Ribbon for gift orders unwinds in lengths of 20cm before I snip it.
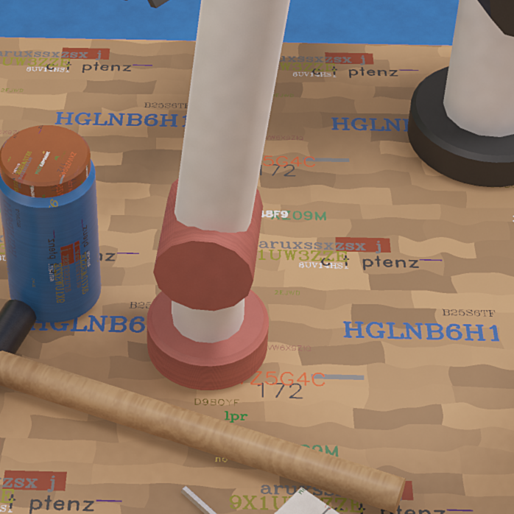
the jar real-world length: 15.4cm
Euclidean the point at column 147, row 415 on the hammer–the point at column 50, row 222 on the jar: 15.3cm
